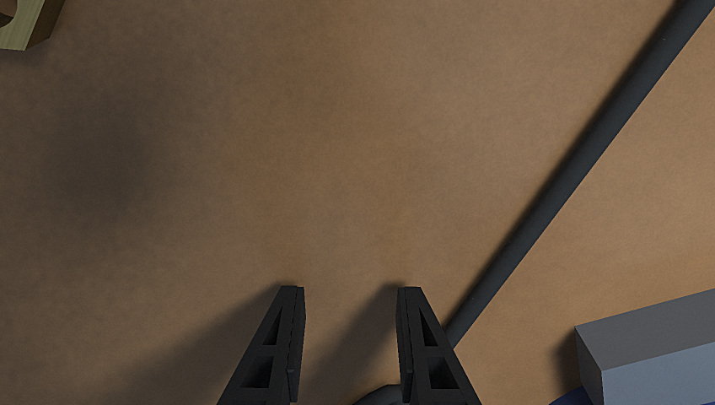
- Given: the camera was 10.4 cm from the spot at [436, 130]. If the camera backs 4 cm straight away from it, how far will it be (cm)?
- 14.4 cm
